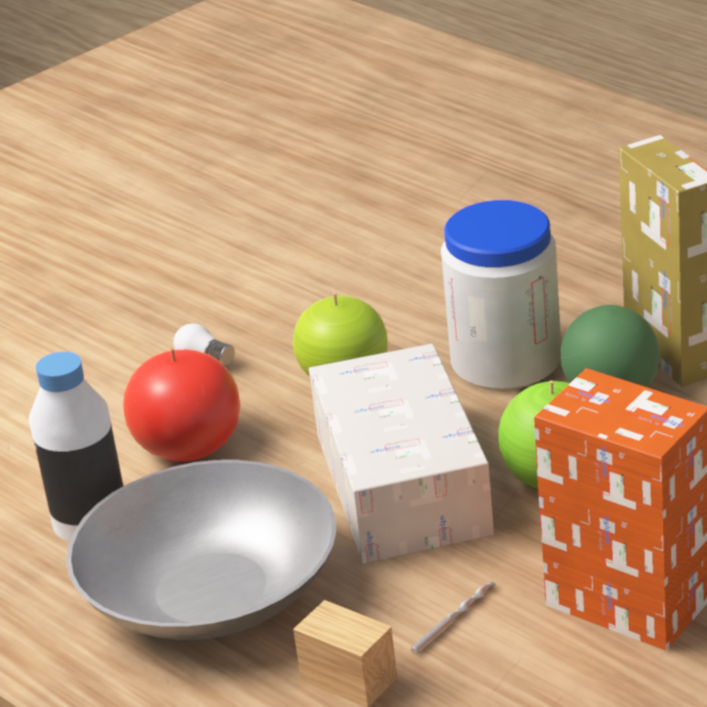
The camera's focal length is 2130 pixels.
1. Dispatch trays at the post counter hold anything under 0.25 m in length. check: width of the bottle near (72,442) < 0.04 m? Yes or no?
No.
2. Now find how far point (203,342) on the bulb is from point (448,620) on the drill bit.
~0.38 m.
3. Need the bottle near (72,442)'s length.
~0.11 m.
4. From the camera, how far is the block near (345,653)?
~1.32 m.
